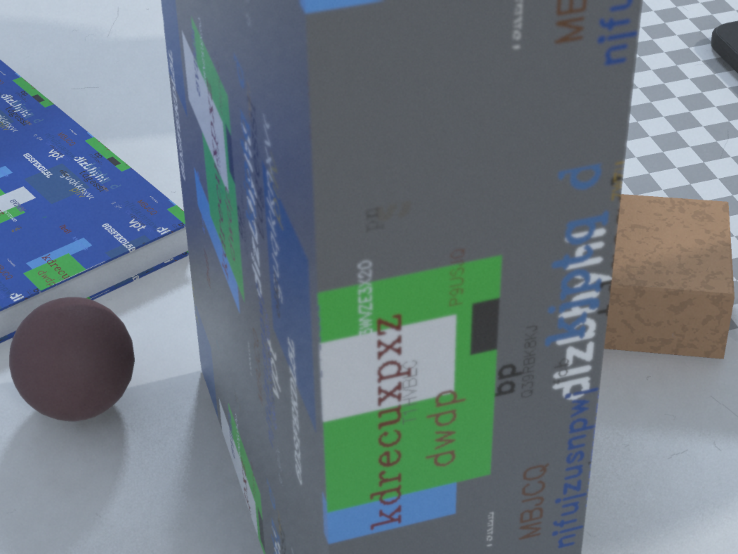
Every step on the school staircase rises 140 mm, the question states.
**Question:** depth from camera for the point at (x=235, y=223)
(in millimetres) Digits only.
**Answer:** 372

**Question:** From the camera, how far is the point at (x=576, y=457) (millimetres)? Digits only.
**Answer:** 341

